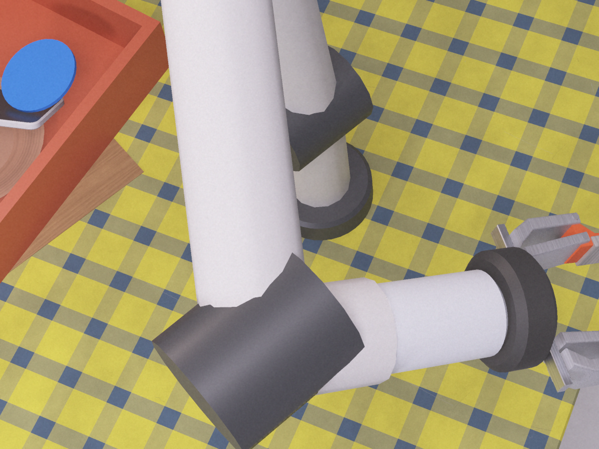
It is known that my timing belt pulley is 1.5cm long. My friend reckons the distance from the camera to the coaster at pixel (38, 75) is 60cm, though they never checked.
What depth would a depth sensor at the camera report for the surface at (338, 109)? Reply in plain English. Depth: 105.9cm.
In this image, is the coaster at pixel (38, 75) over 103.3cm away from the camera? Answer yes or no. Yes
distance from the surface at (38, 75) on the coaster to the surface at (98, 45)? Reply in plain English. My estimate is 10.9cm.
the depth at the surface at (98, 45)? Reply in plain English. 135.1cm, roughly.
